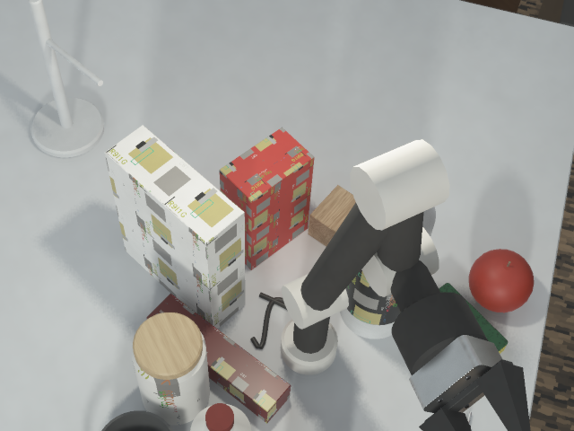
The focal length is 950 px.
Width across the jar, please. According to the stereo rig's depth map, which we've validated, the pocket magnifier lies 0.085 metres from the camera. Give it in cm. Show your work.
Depth ≈ 105.3 cm
Edges: (136, 372), (207, 364)
Apparent size = √((207 − 136)² + (372 − 364)²) = 71 px
Actual size = depth × apparent size / focal length = 105.3 × 71 / 950 = 7.9 cm
